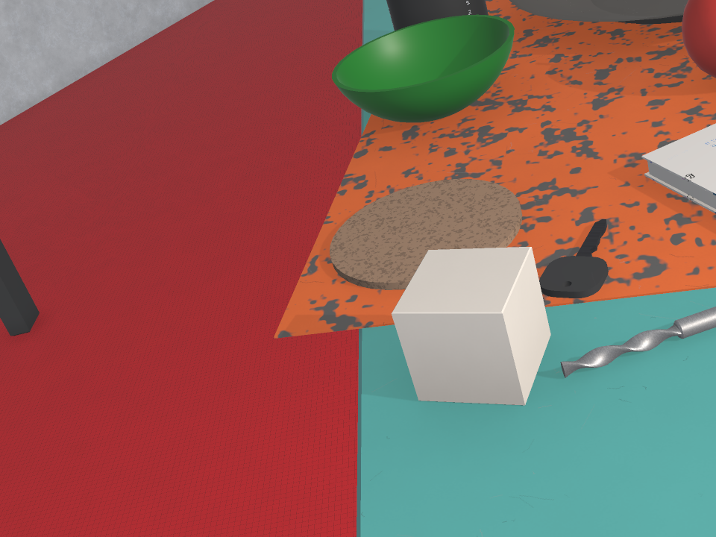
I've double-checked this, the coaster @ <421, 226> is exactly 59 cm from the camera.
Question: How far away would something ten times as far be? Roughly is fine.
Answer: 590 cm

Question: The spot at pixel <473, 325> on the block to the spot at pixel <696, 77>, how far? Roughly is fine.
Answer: 35 cm

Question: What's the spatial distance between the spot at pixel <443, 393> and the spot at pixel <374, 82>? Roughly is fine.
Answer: 40 cm

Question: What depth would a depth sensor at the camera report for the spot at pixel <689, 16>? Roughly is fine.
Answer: 63 cm

